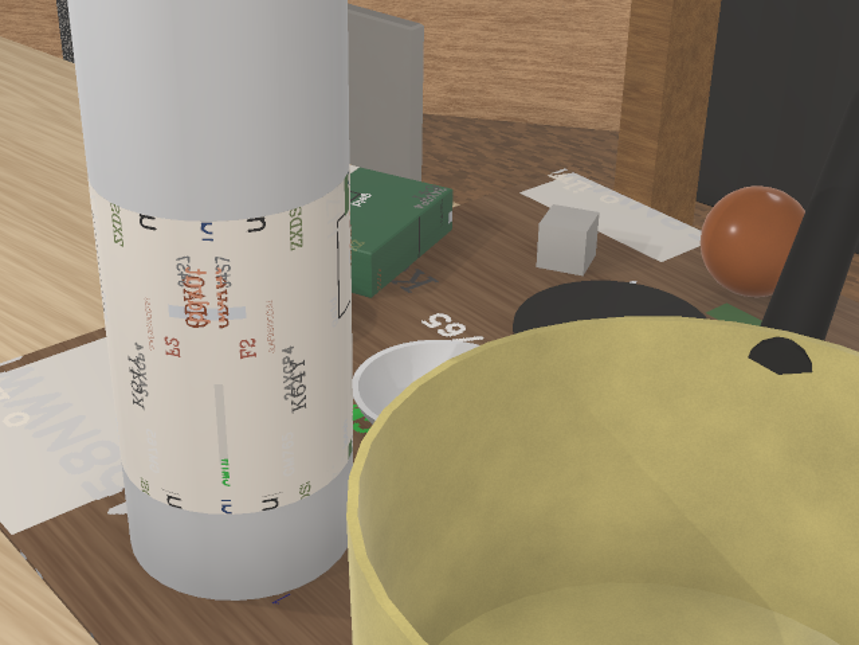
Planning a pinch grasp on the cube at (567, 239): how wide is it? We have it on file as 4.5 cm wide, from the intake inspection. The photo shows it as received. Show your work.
Real span = 4.5 cm (as stated)
Answer: 4.5 cm
